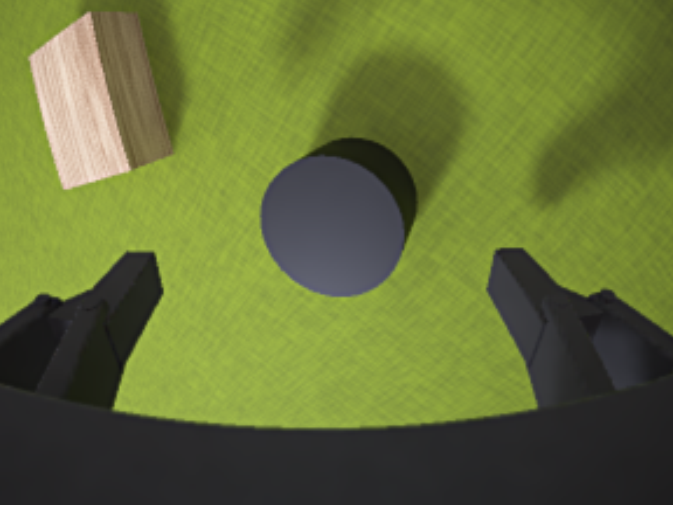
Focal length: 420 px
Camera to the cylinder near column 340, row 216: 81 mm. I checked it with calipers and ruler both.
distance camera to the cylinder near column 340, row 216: 81 mm
